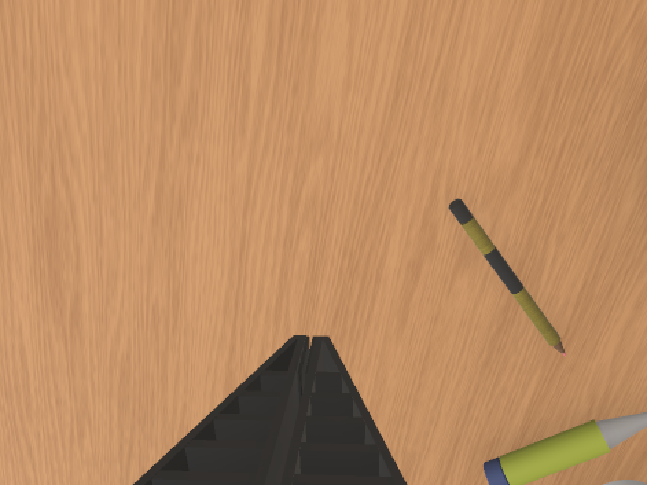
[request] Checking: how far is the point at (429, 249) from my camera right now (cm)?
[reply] approximately 26.5 cm
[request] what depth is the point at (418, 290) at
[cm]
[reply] approximately 27.4 cm
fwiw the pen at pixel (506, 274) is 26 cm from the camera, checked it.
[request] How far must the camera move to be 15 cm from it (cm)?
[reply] 11 cm
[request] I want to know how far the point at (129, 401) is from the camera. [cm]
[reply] approximately 31.9 cm
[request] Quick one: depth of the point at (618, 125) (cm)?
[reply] approximately 23.5 cm
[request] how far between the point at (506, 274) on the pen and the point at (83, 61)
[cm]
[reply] approximately 21.3 cm
